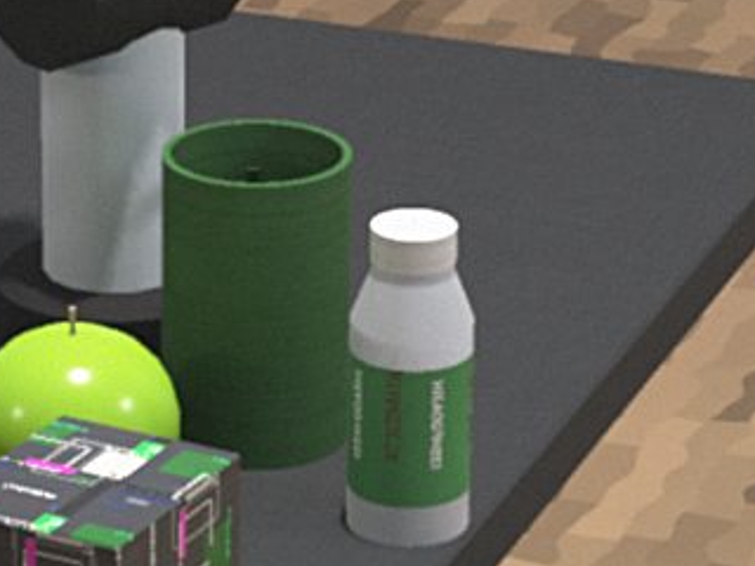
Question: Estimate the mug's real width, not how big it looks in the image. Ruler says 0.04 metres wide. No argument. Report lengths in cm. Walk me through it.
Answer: Actual size ≈ 4.0 cm (from the question)
There's nothing to calculate: the width is 4.0 cm.
